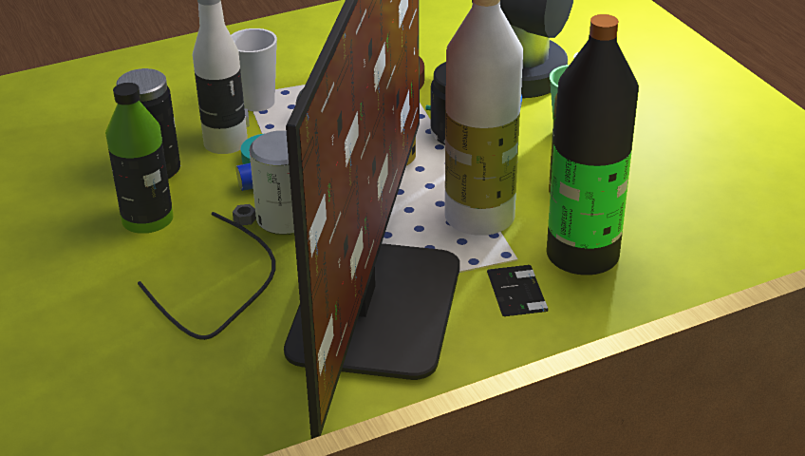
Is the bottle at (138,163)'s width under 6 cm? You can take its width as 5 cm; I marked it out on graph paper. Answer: Yes
